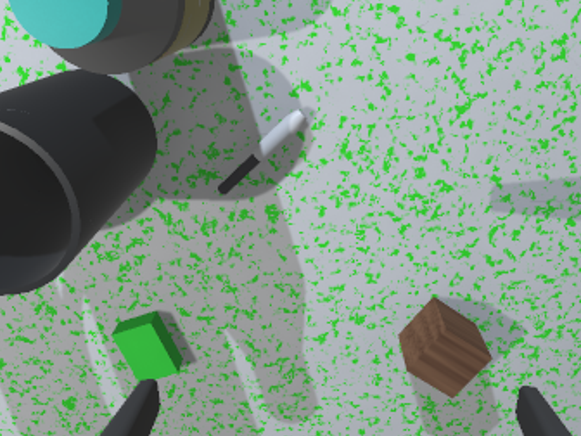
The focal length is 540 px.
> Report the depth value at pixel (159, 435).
Around 0.387 m.
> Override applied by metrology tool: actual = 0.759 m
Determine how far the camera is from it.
0.759 m.
